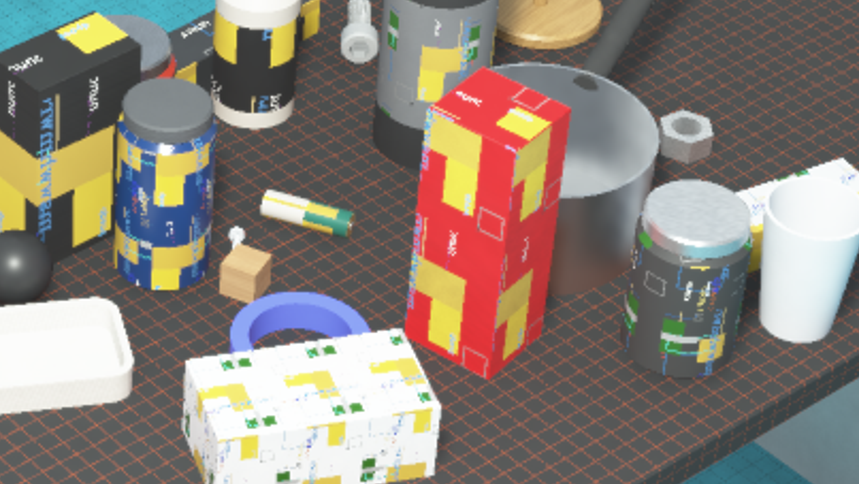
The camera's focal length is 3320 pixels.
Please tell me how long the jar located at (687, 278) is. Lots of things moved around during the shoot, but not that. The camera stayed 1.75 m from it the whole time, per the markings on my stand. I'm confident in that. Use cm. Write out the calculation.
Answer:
Depth = 175.0 cm (your figure)
Opposite edges: (670, 377), (703, 181)
Span in pixels = sqrt((703 - 670)^2 + (377 - 181)^2) = 199 px
Physical span = depth * span in pixels / focal length = 175.0 * 199 / 3320 = 10.5 cm
